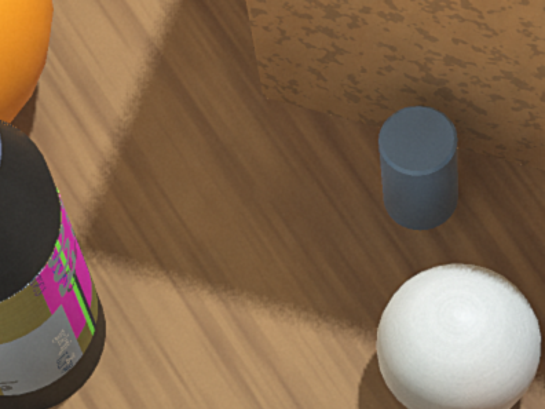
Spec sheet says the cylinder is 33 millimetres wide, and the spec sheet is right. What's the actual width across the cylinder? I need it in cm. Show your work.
Real size = 3.3 cm (from the question)
No estimate is needed, so the answer is 3.3 cm.
